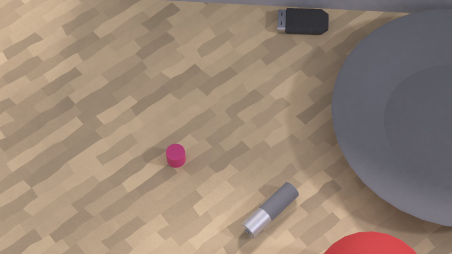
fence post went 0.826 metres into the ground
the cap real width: 0.015 metres
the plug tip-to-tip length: 0.043 metres
